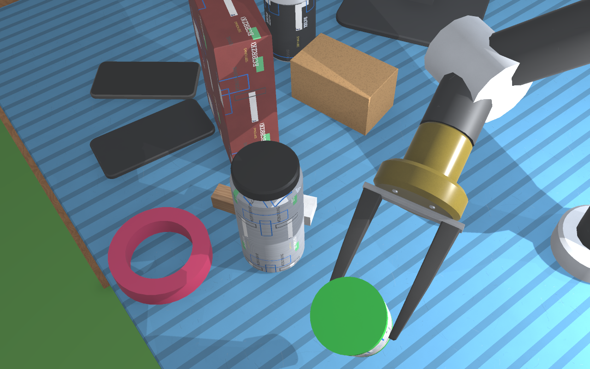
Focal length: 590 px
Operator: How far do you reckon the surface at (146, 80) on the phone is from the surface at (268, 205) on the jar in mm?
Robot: 391
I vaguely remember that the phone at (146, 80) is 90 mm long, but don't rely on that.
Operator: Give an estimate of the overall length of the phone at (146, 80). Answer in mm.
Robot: 153
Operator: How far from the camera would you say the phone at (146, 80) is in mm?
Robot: 864
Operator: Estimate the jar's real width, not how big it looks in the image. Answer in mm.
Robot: 70
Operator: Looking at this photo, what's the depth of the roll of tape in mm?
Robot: 646
